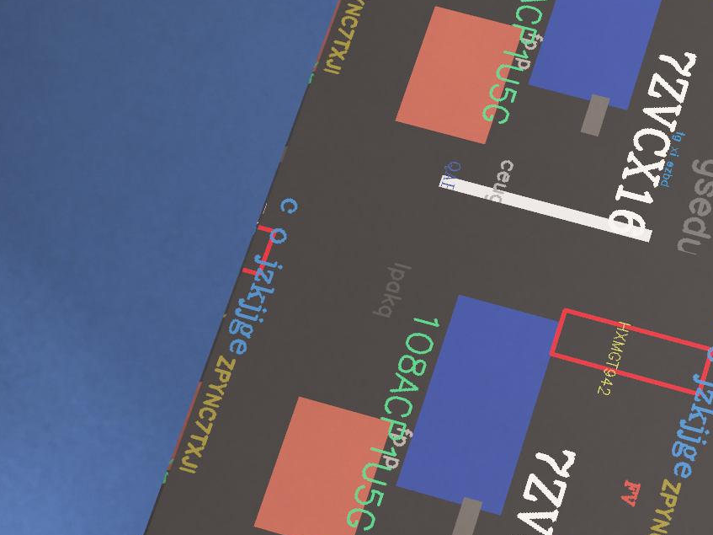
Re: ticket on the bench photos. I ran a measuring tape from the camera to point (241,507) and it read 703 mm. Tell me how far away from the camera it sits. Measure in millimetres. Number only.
703

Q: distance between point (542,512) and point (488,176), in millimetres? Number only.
94

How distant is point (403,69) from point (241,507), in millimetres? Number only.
129

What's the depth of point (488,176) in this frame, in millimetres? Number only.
736

